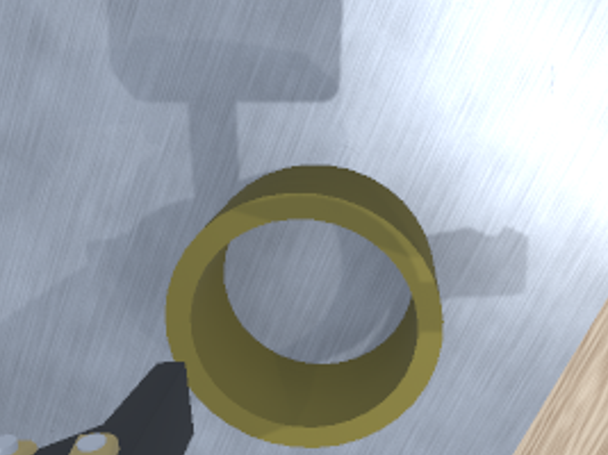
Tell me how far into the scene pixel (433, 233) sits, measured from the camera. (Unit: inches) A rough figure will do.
About 10 inches
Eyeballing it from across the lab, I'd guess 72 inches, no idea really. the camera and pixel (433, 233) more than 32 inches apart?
No
